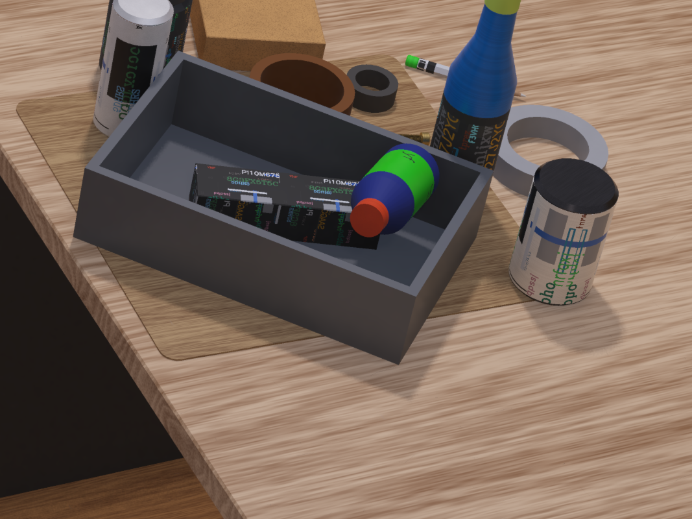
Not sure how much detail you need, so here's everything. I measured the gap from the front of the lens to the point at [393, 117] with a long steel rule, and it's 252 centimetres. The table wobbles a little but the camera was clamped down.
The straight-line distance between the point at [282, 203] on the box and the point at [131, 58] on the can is 15 centimetres.
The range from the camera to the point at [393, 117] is 252 centimetres.
